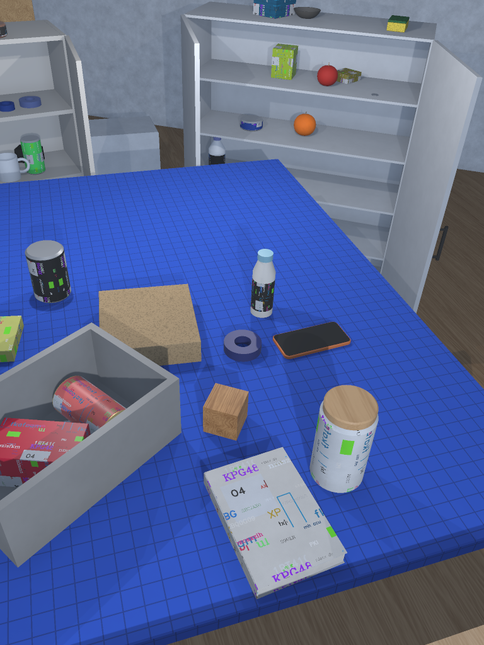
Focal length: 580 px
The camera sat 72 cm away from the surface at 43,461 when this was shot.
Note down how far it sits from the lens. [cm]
72
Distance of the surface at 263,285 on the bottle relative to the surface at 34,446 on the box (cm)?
47.4
